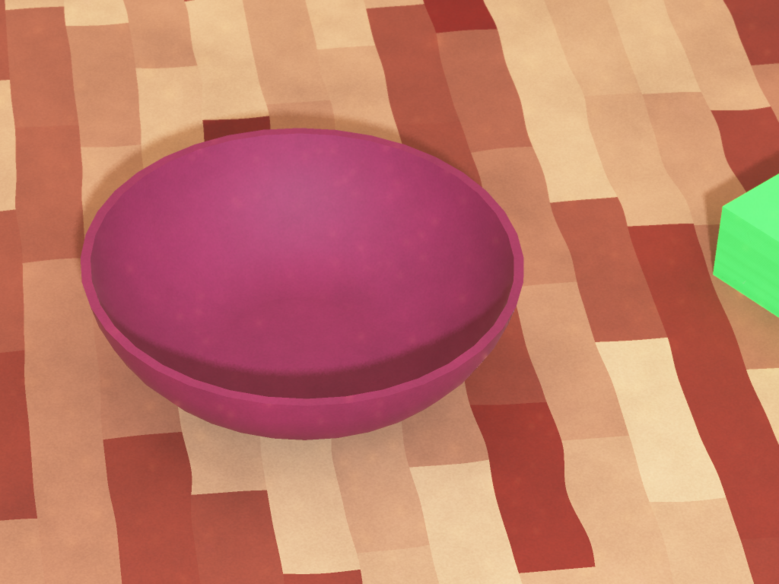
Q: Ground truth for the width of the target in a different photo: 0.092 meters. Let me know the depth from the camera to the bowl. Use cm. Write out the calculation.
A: True size ~ 13.2 cm
Edge pixels: (82, 284), (522, 284)
Size in the image = 522 - 82 = 440 px
Focal length ~ 2630 px
Depth = focal length * true size / size in the image = 2630 * 13.2 / 440 = 78.9 cm
